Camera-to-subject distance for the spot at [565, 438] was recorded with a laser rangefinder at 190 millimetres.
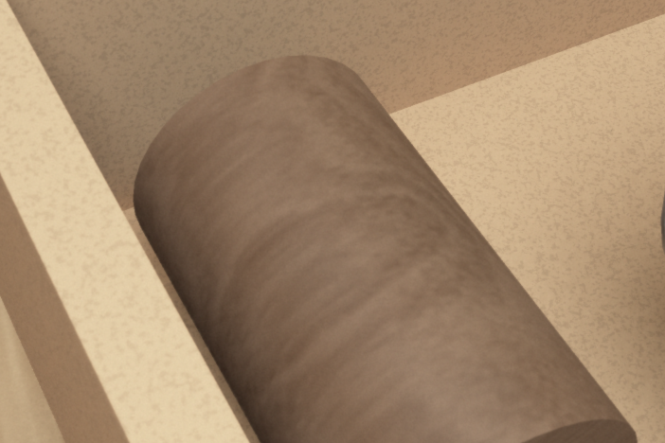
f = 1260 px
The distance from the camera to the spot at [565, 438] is 190 millimetres.
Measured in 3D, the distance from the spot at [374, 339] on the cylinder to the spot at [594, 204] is 105 millimetres.
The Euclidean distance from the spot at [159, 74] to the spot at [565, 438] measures 113 millimetres.
